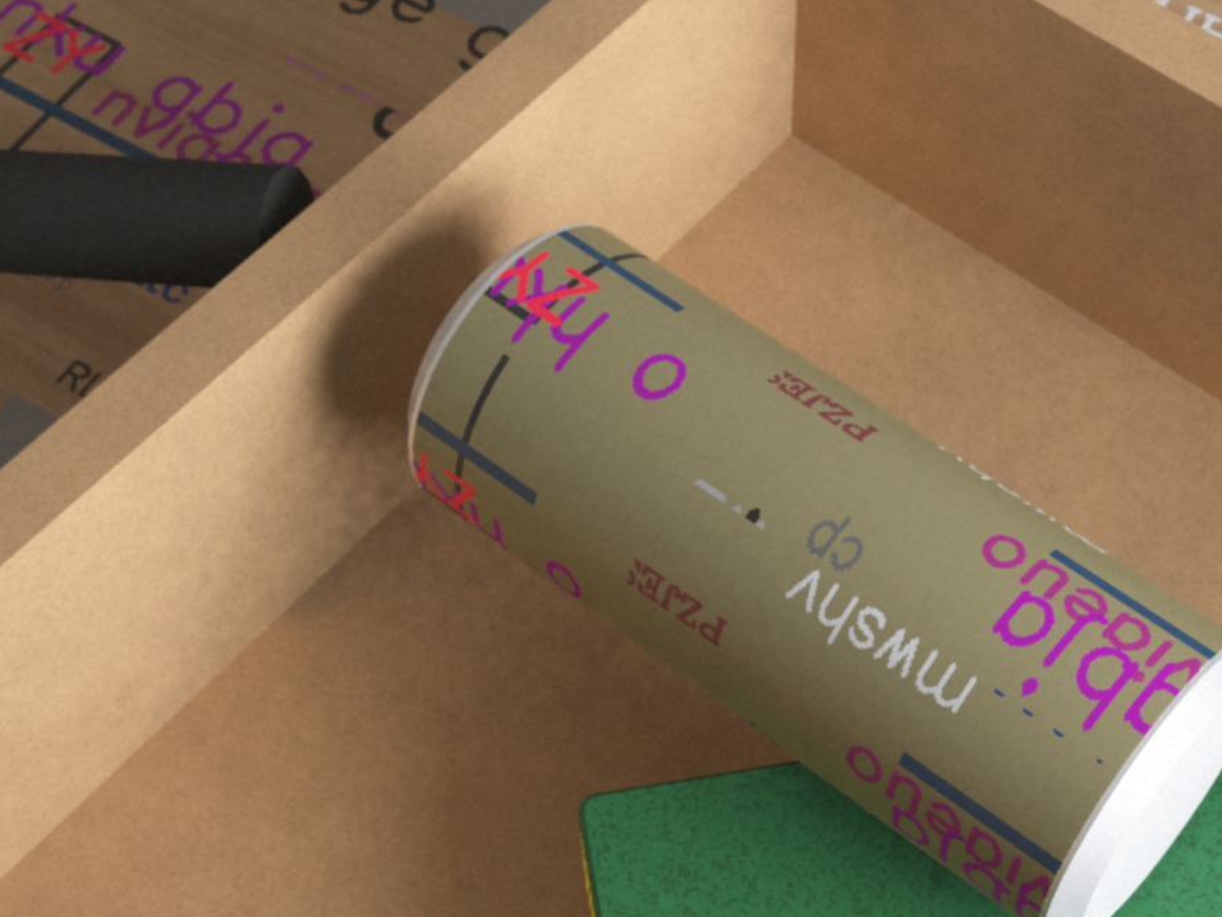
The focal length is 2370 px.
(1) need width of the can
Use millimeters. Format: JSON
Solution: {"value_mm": 52}
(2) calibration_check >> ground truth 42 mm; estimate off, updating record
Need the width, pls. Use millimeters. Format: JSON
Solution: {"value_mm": 42}
